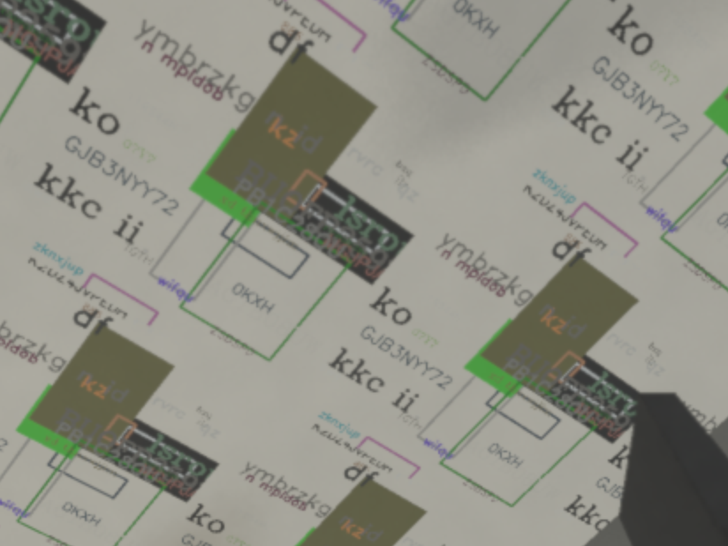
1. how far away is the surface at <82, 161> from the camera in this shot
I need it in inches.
about 6 inches
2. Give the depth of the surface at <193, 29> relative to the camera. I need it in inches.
about 6 inches
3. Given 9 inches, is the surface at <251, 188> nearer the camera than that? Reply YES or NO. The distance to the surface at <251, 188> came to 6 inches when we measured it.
YES
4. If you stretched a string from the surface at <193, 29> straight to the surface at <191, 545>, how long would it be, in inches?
about 4 inches
